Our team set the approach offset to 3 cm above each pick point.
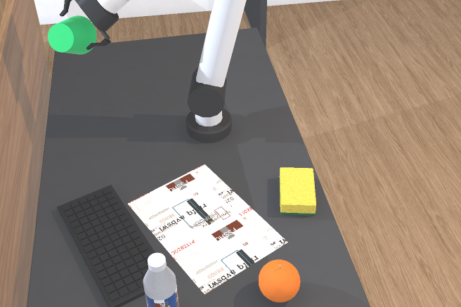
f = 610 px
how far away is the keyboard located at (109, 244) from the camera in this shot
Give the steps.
True size ≈ 12.8 cm
Edge pixels: (83, 259), (140, 230)
Apparent size = √((140 - 83)² + (259 - 230)²) = 64 px
Distance from the camera = focal length · true size / apparent size = 610 · 12.8 / 64 = 122.0 cm
